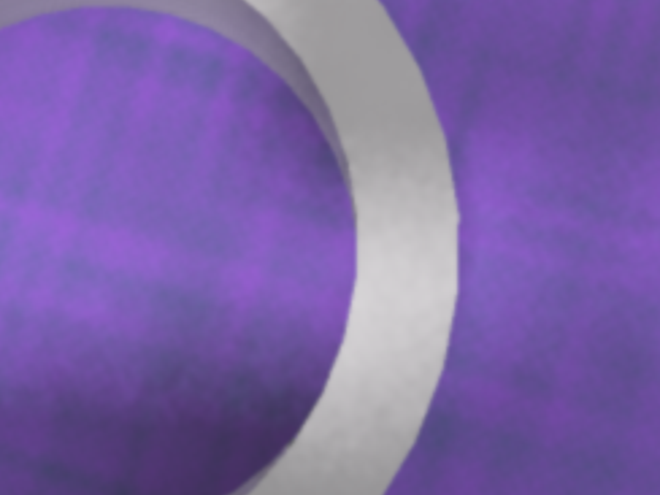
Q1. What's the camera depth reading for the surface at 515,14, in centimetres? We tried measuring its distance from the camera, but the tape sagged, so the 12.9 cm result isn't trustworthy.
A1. 12.3

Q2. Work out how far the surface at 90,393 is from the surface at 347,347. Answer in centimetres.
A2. 4.4

